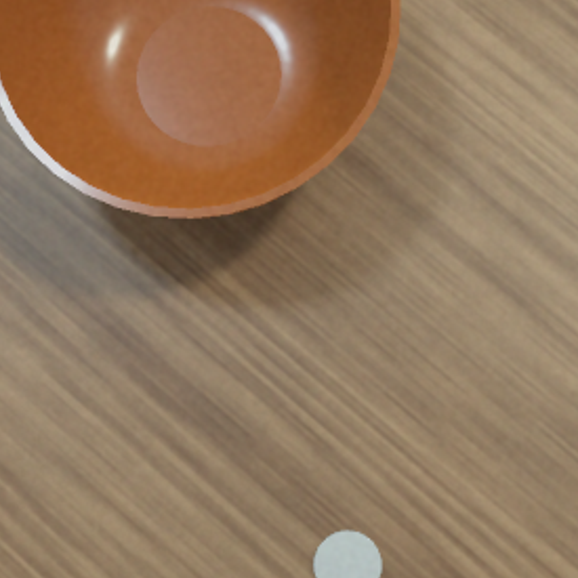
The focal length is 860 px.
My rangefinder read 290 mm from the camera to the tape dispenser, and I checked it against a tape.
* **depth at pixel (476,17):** 332 mm
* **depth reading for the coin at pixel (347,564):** 289 mm
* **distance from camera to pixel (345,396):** 304 mm
